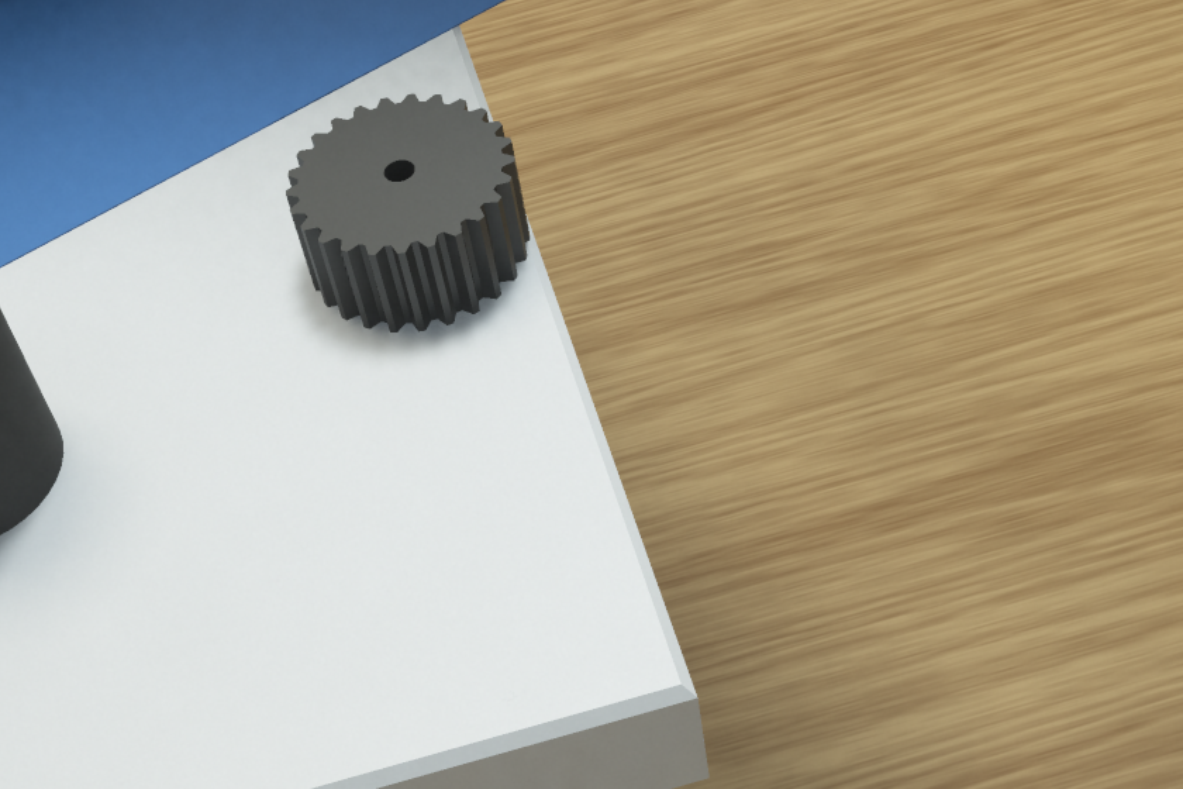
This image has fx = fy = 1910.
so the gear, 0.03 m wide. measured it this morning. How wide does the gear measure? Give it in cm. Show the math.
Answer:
Physical span ≈ 3.0 cm (your figure)
There's nothing to calculate: the width is 3.0 cm.
